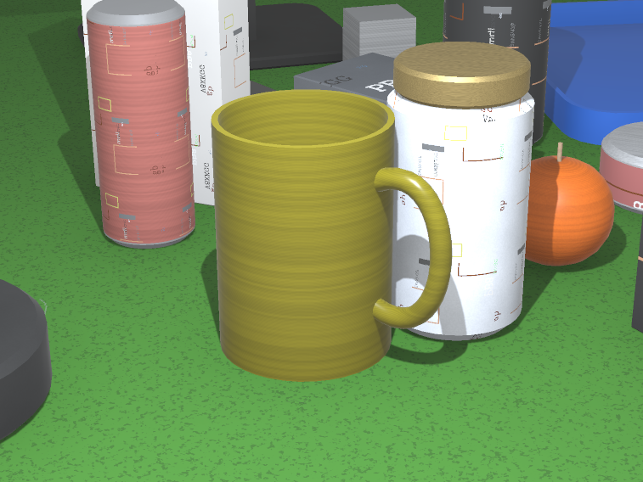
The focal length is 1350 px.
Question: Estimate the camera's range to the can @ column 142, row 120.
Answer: About 0.726 m.

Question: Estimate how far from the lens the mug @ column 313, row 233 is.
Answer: About 0.592 m.

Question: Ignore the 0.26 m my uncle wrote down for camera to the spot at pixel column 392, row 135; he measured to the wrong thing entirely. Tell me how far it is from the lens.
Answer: About 0.606 m.

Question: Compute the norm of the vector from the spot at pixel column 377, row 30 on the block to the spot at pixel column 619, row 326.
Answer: About 0.44 m.

